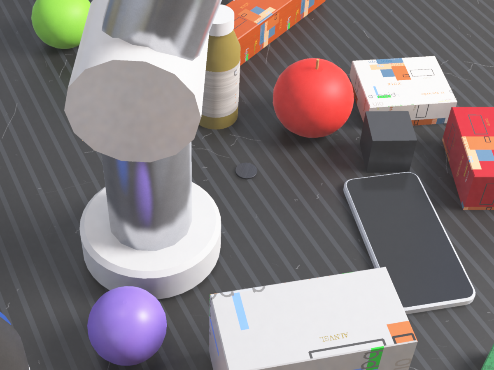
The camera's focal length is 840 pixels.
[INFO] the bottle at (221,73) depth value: 0.752 m
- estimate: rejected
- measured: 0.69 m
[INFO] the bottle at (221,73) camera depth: 0.69 m
